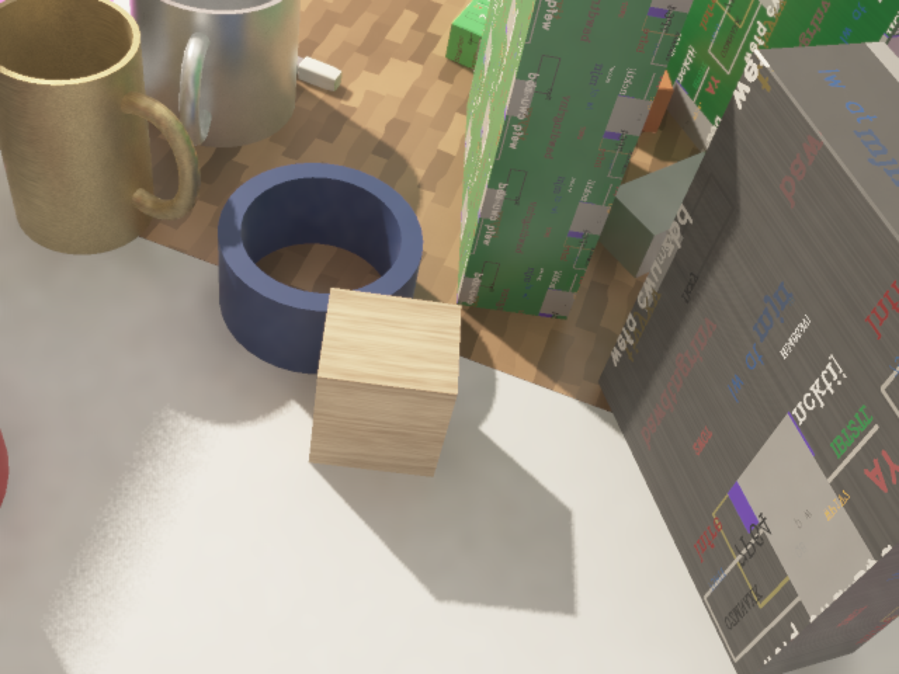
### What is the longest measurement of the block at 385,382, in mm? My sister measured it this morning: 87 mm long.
87

